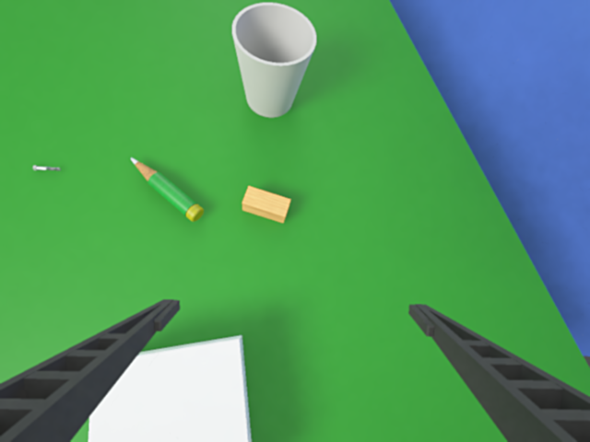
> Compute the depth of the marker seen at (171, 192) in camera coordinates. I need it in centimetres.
Roughly 28.3 centimeters.
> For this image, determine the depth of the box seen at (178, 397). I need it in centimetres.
Roughly 20.2 centimeters.
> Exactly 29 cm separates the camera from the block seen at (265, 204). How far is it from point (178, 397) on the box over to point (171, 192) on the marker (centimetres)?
Roughly 17.6 centimeters.
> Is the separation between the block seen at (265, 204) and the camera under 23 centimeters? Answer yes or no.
No.
